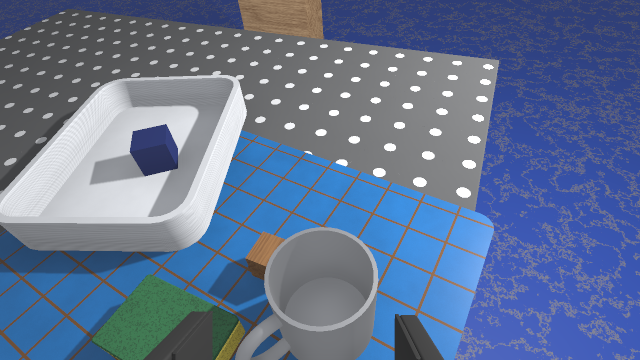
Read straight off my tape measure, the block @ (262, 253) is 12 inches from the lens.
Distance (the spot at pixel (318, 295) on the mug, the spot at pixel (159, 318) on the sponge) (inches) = 5
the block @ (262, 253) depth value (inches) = 12
